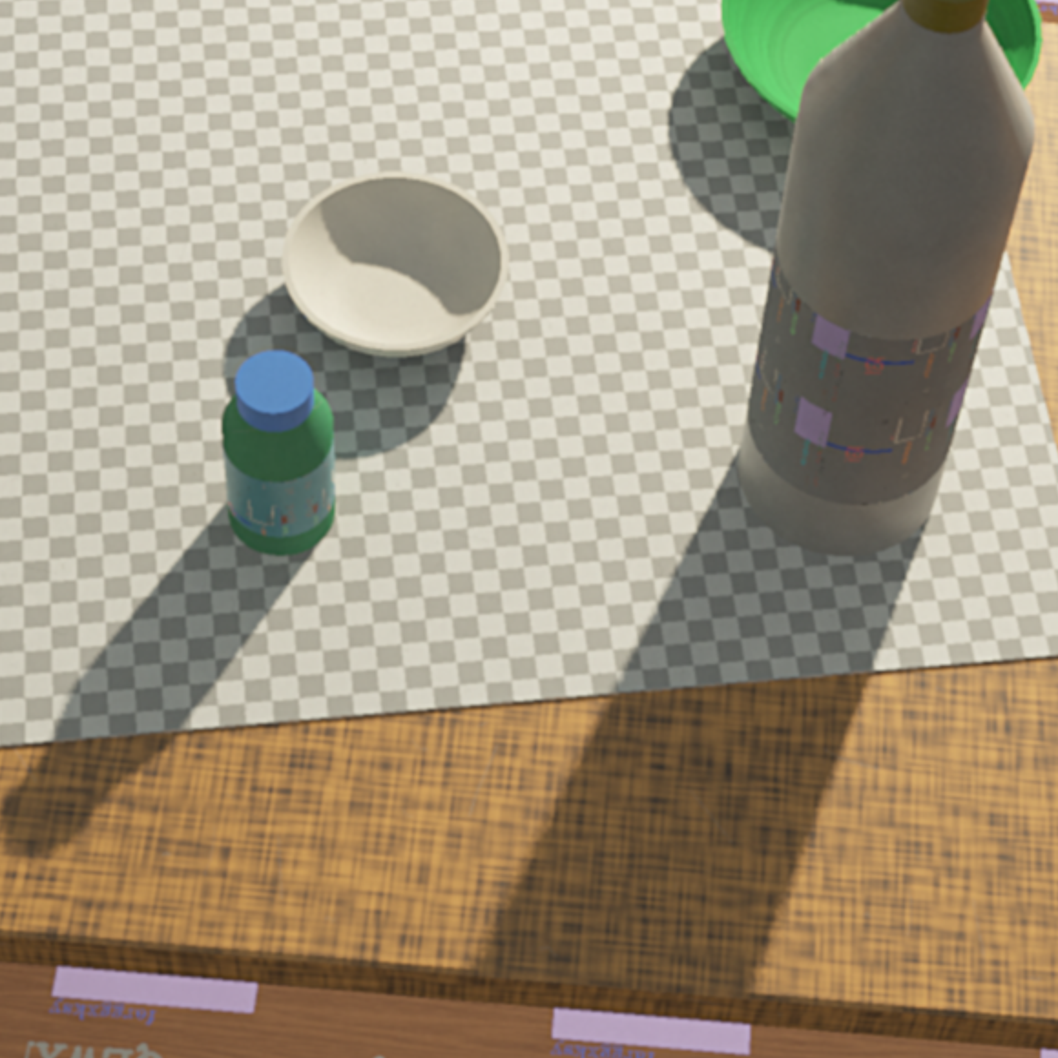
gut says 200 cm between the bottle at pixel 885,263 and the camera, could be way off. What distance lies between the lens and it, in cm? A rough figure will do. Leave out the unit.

107

